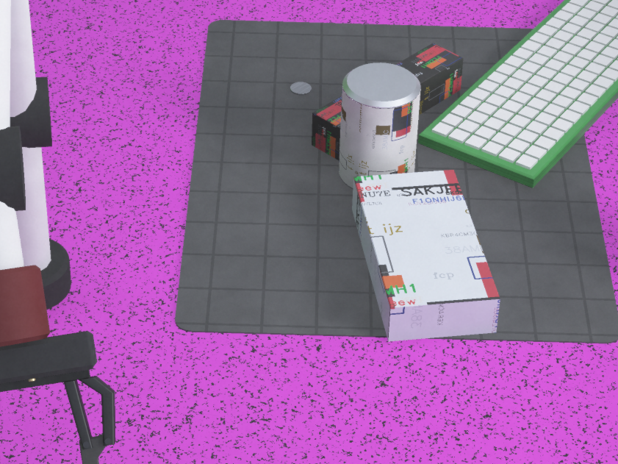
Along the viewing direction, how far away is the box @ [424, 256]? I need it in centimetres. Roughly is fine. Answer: 156 cm
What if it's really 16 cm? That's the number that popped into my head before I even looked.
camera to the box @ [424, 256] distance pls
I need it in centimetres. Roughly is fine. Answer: 156 cm
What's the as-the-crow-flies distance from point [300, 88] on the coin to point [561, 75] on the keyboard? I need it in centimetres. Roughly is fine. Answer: 27 cm
